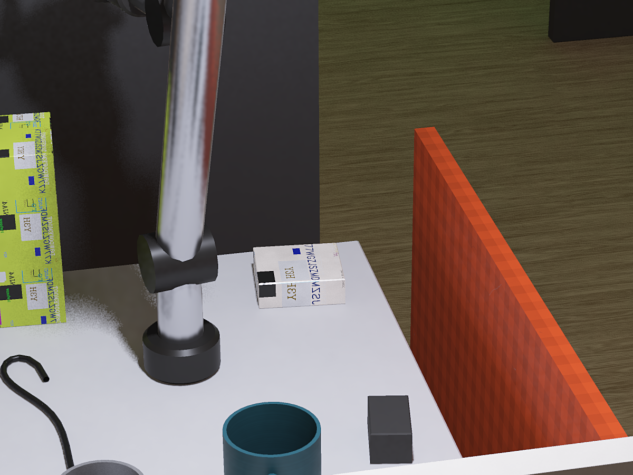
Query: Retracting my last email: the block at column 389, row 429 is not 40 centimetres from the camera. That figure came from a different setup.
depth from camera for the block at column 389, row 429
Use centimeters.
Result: Approx. 152 centimetres
